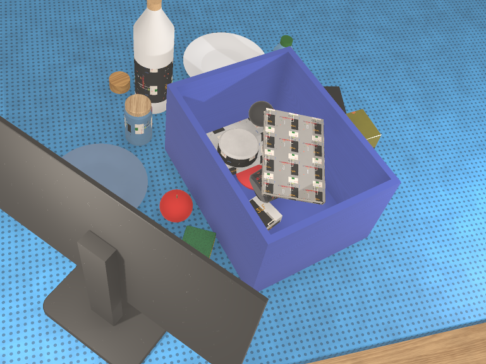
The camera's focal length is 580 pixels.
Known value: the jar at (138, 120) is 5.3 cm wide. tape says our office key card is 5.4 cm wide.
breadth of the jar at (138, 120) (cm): 5.3
